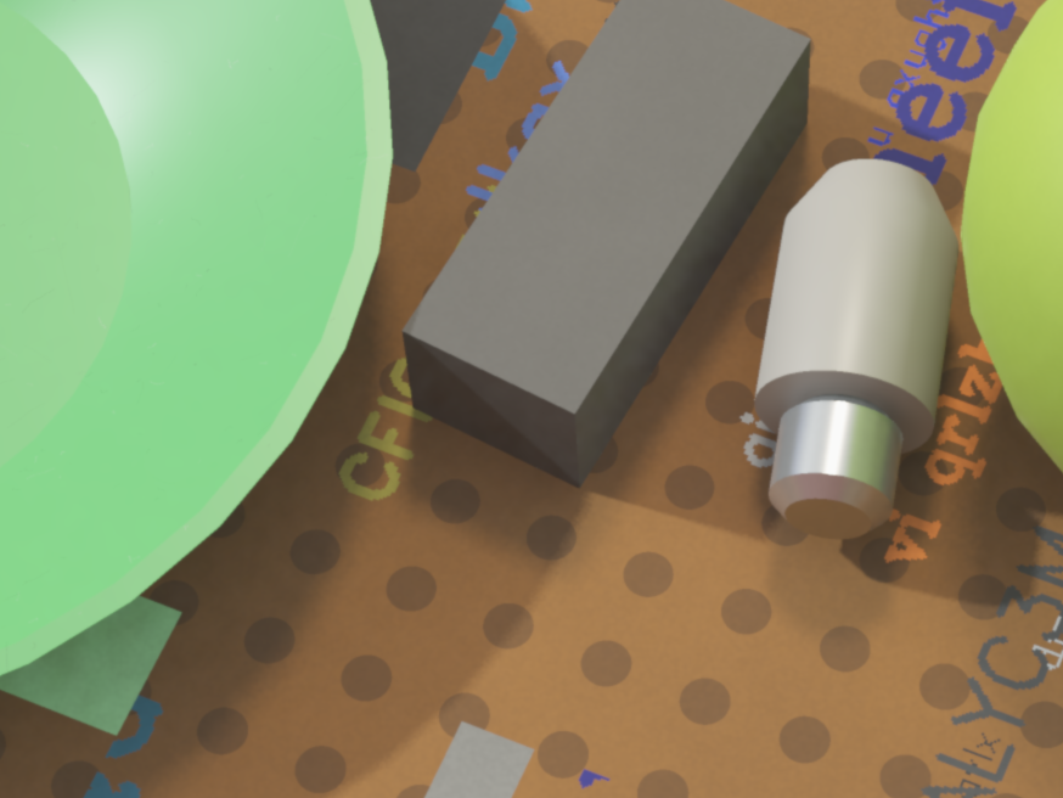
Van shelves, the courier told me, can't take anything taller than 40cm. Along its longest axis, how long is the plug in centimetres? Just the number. 4.7
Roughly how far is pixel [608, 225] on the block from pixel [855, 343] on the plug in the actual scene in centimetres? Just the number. 3.4
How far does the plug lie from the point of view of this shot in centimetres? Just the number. 47.5
